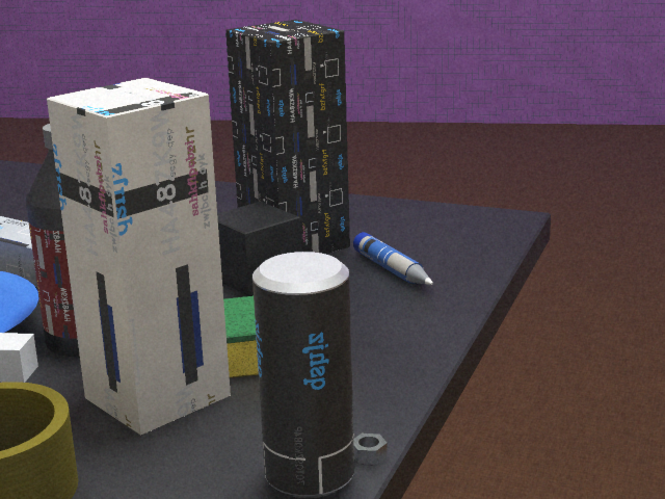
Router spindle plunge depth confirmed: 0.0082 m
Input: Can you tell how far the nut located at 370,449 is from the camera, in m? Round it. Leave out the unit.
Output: 0.66
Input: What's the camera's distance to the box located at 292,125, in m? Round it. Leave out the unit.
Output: 0.92
